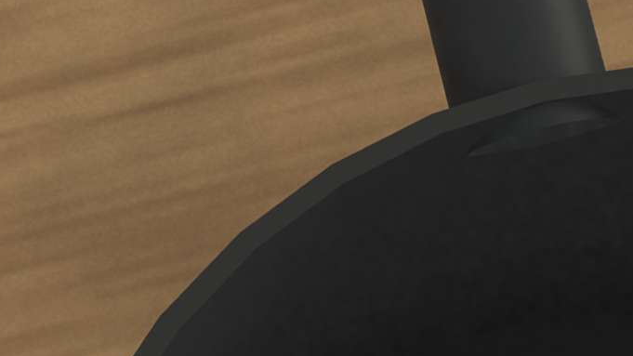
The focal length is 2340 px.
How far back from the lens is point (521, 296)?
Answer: about 37.4 centimeters
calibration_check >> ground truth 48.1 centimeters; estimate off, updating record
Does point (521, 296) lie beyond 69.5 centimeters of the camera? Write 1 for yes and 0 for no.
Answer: 0
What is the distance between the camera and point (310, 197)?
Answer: about 38.4 centimeters
